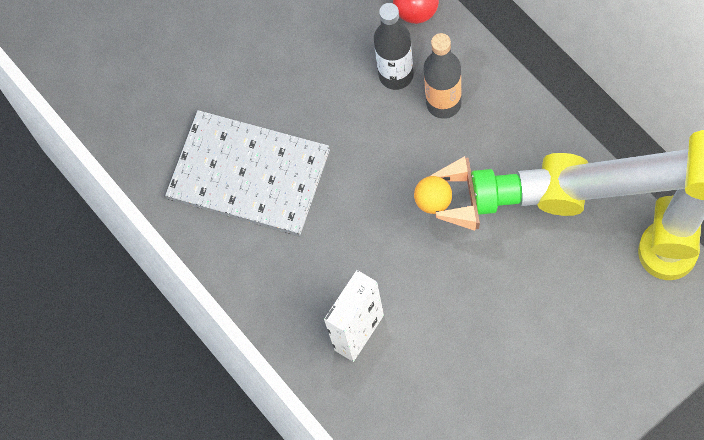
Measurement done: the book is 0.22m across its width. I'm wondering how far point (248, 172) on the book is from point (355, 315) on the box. 0.52m
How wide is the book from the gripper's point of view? 0.22m
